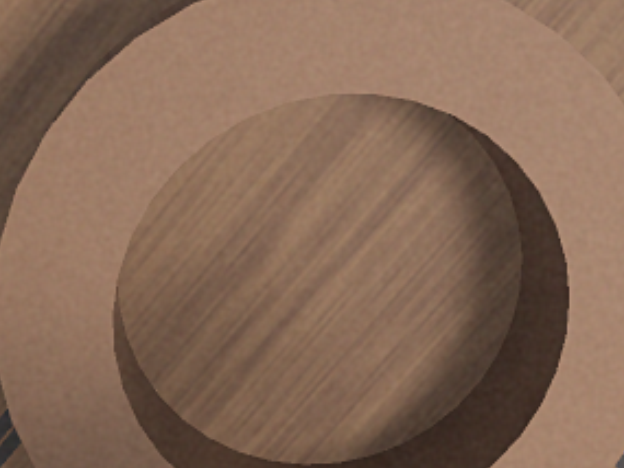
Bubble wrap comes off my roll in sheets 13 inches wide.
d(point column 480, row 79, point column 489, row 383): 2.5 inches
